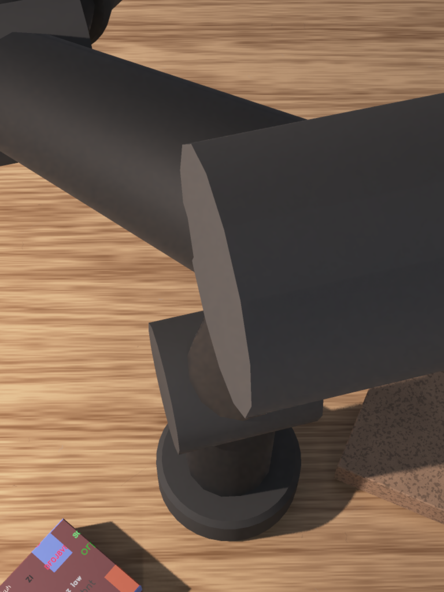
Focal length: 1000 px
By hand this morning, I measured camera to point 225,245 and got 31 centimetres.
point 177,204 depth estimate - 39 centimetres
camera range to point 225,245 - 31 centimetres
